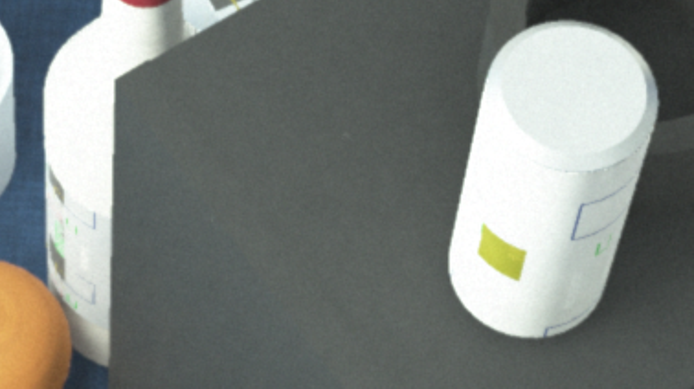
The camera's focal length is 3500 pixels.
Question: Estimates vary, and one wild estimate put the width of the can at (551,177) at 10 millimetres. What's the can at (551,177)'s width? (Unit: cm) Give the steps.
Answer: Depth ≈ 111.3 cm
Endpoints: (471, 155), (629, 203)
Span in pixels = √((629 - 471)² + (203 - 155)²) = 165 px
Real span = depth · span in pixels / focal length = 111.3 · 165 / 3500 = 5.2 cm
